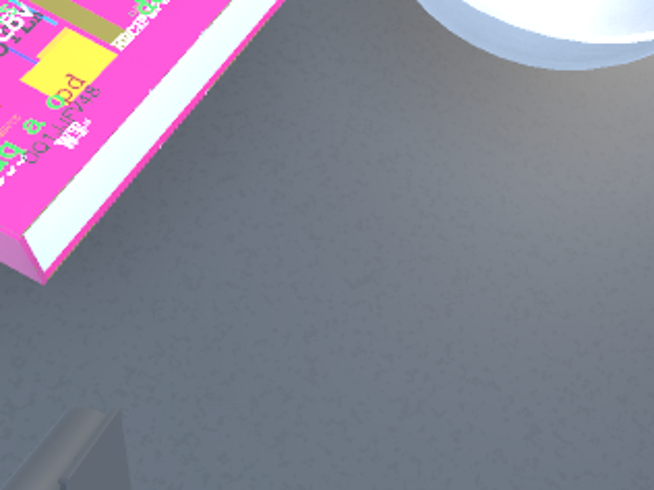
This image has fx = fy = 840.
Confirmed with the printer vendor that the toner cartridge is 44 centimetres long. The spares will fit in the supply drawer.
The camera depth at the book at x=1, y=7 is 26.2 centimetres.
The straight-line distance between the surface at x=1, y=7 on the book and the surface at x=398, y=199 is 12.8 centimetres.
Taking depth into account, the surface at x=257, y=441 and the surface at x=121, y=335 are 5 centimetres apart.
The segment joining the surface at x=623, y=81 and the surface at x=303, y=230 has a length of 13.6 centimetres.
